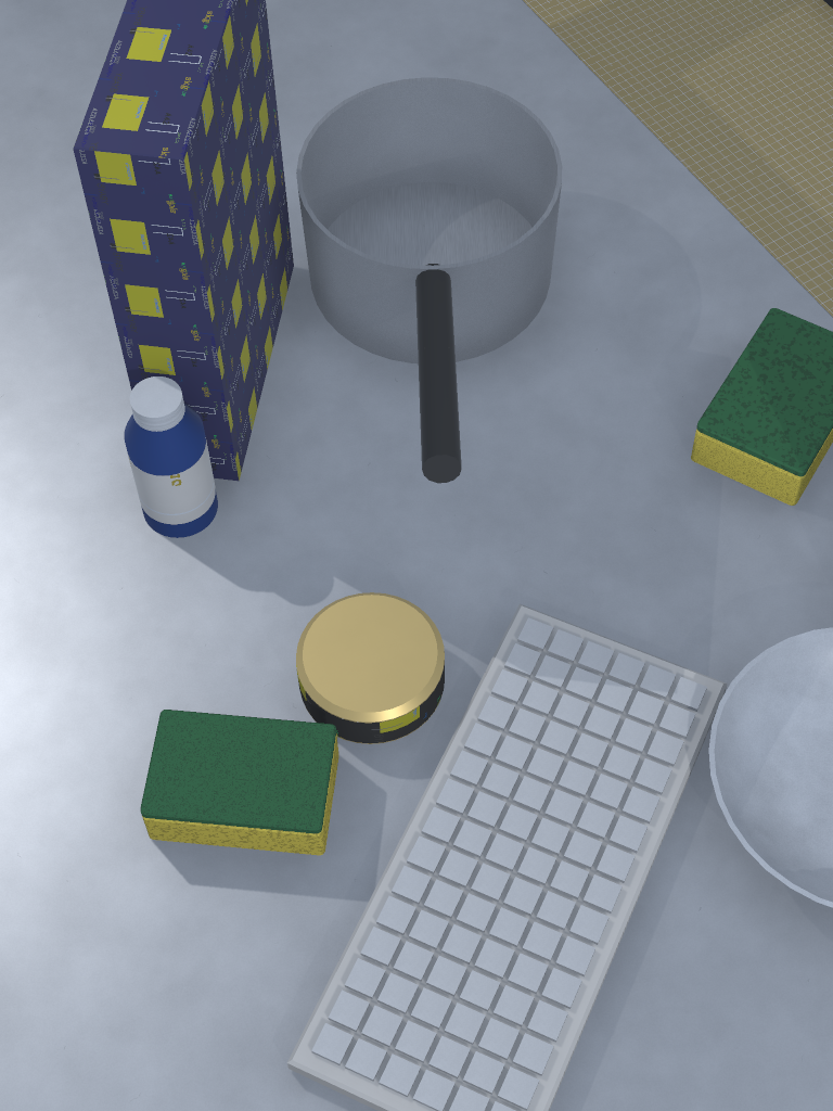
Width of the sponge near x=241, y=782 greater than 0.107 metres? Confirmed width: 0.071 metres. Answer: No.
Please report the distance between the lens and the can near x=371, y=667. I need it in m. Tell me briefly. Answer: That's 0.989 metres.
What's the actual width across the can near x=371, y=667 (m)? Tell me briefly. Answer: 0.083 metres wide.
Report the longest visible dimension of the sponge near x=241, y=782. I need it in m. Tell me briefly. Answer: It's 0.101 metres long.
